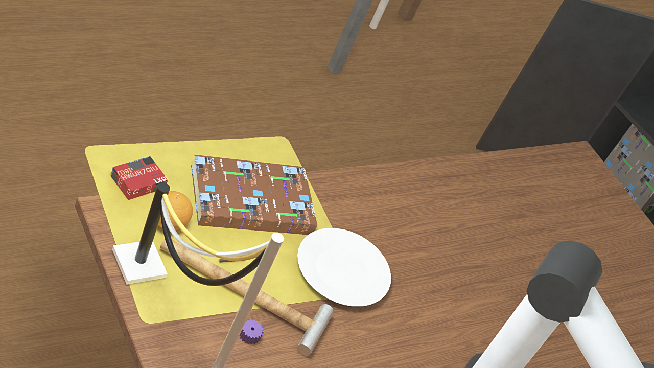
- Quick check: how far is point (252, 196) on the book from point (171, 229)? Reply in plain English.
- In the real scene, point (252, 196) on the book and point (171, 229) are separated by 0.34 metres, point to point.
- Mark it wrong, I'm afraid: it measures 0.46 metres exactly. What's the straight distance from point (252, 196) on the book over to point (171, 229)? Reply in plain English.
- The straight-line distance between point (252, 196) on the book and point (171, 229) is 0.46 metres.
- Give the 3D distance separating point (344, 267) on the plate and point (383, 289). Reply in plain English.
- Going straight from point (344, 267) on the plate to point (383, 289) covers 0.12 metres.
